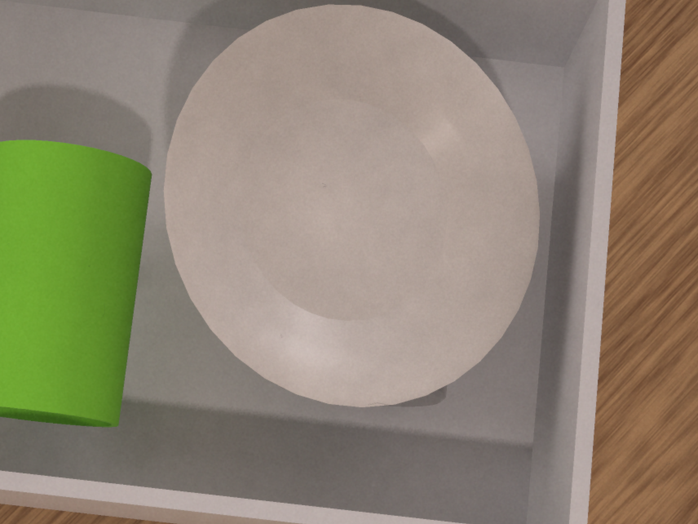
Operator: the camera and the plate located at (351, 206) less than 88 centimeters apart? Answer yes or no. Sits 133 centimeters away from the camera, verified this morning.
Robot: no
